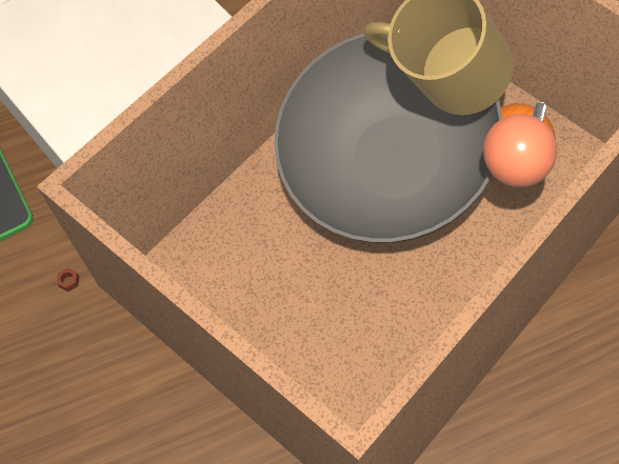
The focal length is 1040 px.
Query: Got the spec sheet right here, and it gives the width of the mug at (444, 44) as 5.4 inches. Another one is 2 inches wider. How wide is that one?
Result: 7.4 inches
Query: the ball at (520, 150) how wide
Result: 2.7 inches
